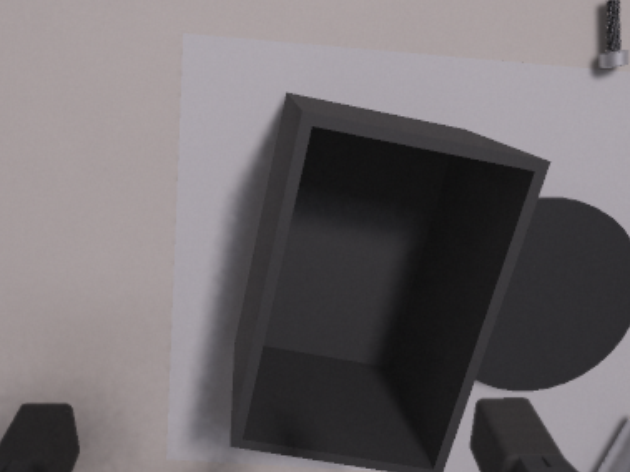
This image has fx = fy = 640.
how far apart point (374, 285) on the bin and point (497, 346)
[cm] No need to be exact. 7 centimetres.
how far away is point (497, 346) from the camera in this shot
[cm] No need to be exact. 33 centimetres.
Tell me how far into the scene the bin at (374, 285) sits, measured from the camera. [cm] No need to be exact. 31 centimetres.
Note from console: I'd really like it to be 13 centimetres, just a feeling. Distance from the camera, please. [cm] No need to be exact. 31 centimetres.
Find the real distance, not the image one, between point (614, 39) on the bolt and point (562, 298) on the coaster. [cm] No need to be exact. 12 centimetres.
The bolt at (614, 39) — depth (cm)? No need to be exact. 29 centimetres.
